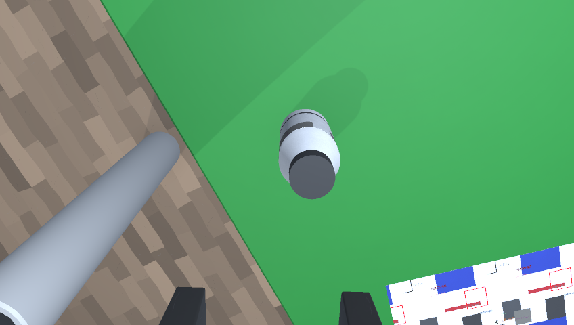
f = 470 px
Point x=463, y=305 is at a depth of 47 cm.
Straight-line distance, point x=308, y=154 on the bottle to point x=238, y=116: 13 cm.
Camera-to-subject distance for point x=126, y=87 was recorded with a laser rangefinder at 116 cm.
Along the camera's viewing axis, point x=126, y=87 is 116 cm out.
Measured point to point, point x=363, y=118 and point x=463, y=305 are 24 cm apart.
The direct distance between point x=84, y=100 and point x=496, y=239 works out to 102 cm.
